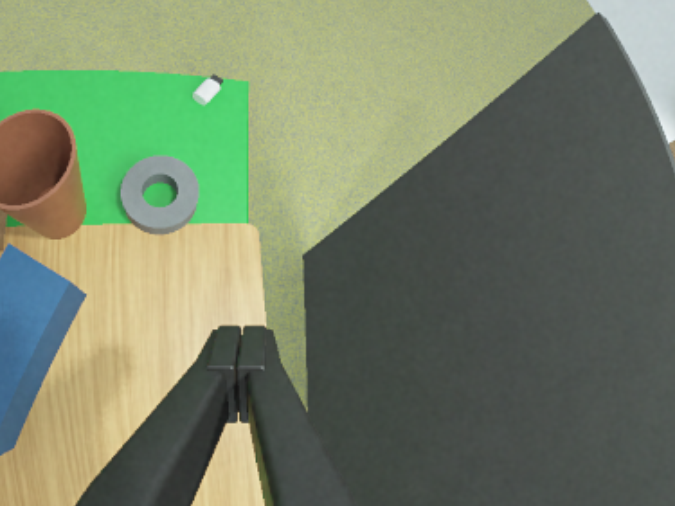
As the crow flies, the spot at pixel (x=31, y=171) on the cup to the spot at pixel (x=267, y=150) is 1008 mm.
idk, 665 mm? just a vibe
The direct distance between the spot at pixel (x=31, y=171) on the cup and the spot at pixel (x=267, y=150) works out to 1008 mm.
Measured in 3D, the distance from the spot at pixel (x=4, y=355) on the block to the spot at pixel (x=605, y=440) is 515 mm.
